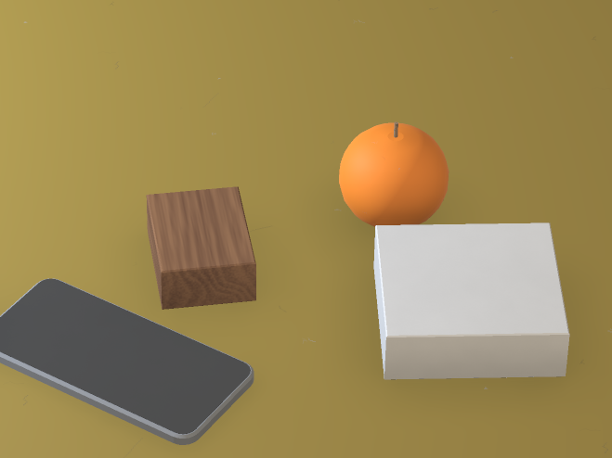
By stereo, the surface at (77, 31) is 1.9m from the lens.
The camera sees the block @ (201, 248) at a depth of 1.67m.
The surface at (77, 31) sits 1.9m from the camera.
